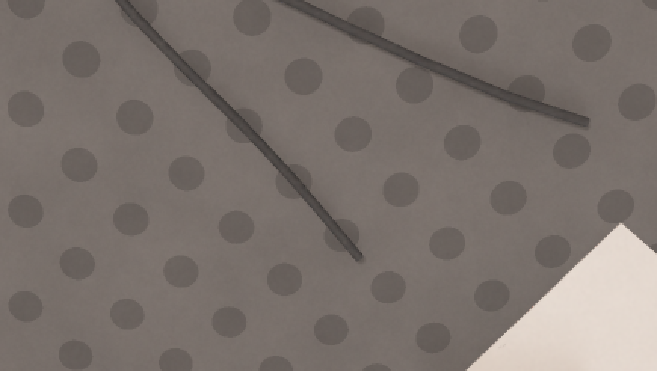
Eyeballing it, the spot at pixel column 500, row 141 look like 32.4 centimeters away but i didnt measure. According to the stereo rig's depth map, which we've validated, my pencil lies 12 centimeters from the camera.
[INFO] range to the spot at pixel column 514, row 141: 33.3 centimeters
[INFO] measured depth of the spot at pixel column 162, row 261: 34 centimeters
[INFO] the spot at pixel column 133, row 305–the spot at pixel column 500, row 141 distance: 16.2 centimeters
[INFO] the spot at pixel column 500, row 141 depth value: 33.3 centimeters
